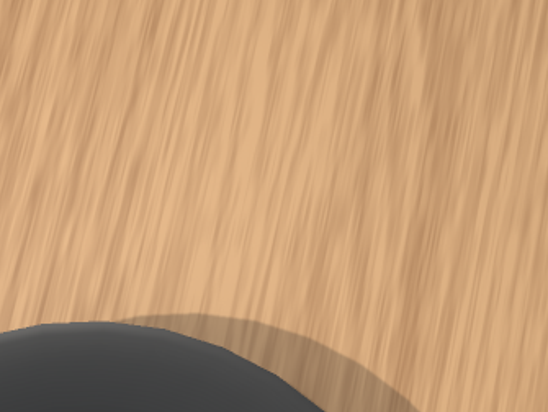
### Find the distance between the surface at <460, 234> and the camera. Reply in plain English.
That's 0.247 metres.

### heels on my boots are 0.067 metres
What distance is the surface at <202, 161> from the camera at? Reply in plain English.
0.246 metres from the camera.

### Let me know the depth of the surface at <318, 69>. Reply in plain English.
0.255 metres or so.

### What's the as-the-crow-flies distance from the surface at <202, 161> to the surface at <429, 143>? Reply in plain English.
Looks like 0.066 metres.

